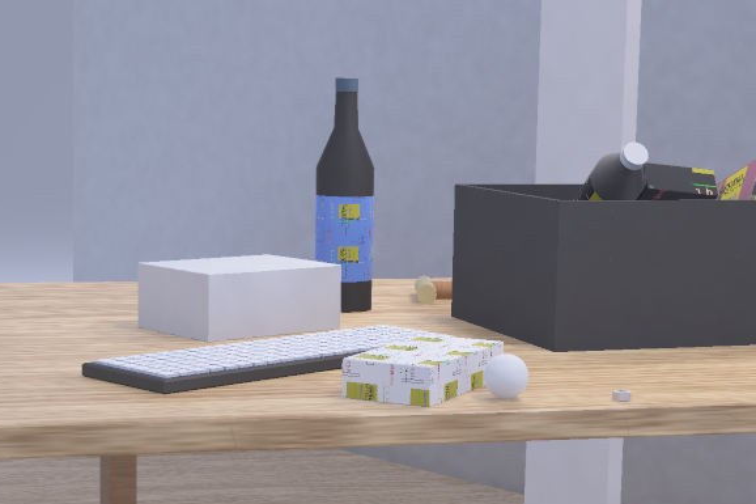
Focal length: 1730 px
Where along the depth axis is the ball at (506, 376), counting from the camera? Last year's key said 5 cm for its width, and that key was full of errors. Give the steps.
Real size ≈ 4.1 cm
Endpoints: (490, 360), (521, 391)
Apparent size = √((521 - 490)² + (391 - 360)²) = 44 px
Distance from the camera = focal length · real size / apparent size = 1730 · 4.1 / 44 = 161.2 cm
